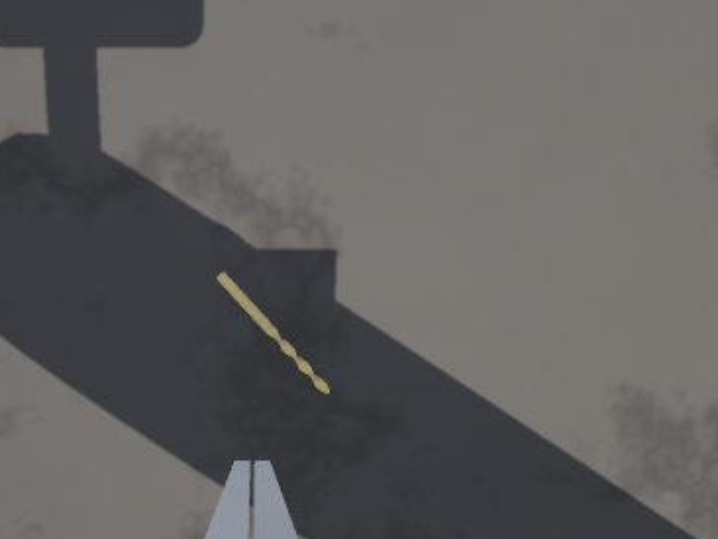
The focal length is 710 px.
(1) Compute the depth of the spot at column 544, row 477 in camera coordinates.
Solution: 0.295m
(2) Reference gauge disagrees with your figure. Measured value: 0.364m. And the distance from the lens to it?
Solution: 0.364m
